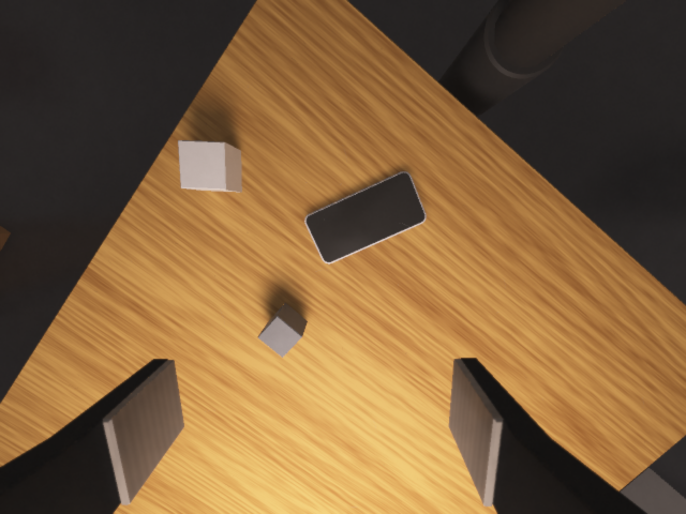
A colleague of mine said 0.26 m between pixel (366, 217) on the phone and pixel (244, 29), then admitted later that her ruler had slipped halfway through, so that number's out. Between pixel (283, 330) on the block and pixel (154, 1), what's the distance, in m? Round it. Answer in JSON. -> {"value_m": 1.39}
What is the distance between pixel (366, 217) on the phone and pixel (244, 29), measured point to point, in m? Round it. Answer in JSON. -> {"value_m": 0.25}
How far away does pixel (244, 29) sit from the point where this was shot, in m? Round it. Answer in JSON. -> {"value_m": 0.32}
